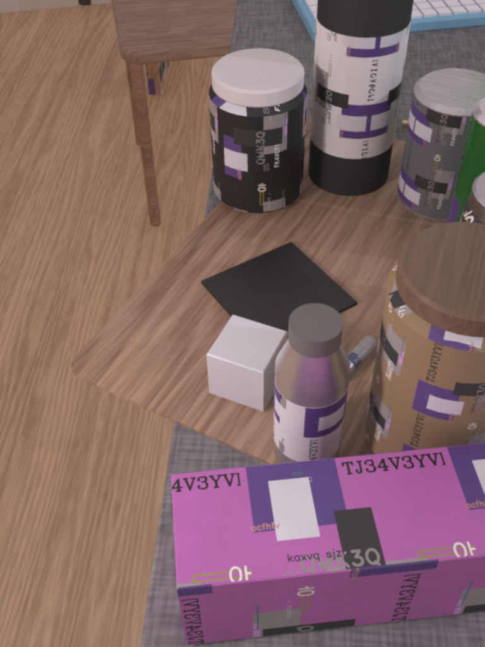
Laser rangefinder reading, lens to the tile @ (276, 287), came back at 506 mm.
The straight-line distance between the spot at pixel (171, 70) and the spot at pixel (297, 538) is 1929 mm.
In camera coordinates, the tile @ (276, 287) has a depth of 506 mm.
